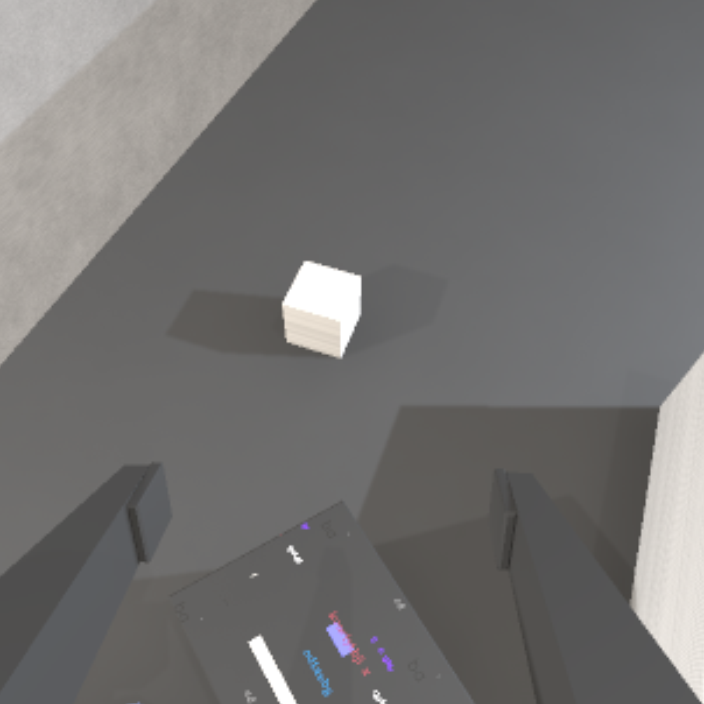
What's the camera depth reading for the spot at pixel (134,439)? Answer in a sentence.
That's 13.9 in.
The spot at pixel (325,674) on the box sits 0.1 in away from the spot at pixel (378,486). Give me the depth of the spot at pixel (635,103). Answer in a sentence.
I'd estimate 21 in.
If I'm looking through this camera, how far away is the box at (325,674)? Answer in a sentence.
It's roughly 8.8 in from the lens.
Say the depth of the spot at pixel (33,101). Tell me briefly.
Roughly 28 in.
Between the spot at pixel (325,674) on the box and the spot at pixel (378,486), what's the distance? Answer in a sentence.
Roughly 5 in. The 0.1 in figure must have the wrong number or unit.
